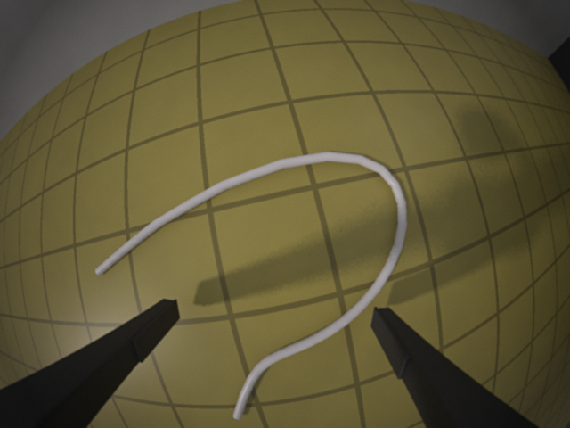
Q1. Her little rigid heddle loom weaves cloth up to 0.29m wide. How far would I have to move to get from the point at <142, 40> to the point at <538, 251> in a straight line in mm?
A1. I get 437 mm.

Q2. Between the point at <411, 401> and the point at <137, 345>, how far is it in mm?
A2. Straight line: 161 mm.

